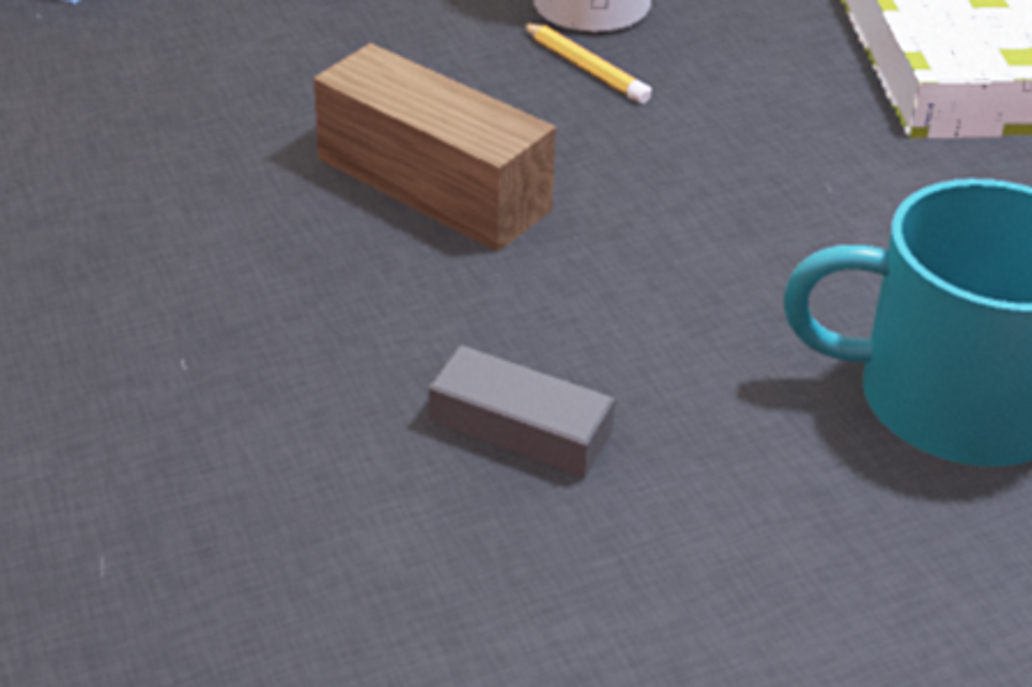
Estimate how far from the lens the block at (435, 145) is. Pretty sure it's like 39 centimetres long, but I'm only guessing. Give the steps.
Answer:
Actual size ≈ 12.8 cm
Opposite edges: (316, 84), (550, 201)
Size in the image = √((550 − 316)² + (201 − 84)²) = 262 px
Focal length ≈ 1600 px
Depth = focal length × actual size / size in the image = 1600 × 12.8 / 262 = 78.2 cm
